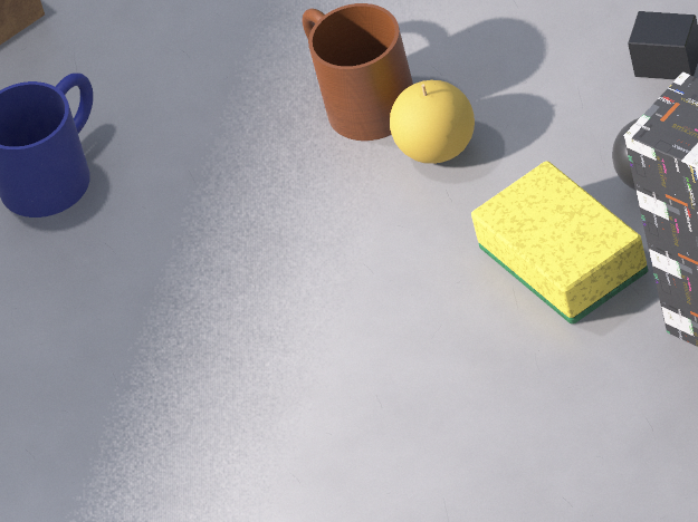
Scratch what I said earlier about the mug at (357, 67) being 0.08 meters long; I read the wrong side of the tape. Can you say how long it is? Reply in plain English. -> Roughly 0.1 meters at its longest.
